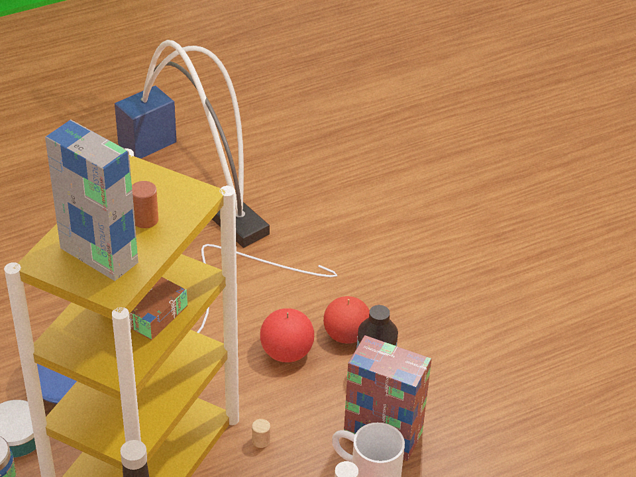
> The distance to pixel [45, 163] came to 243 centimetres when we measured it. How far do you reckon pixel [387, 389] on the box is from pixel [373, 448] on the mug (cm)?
11 centimetres
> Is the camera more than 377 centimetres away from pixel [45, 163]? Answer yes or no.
No
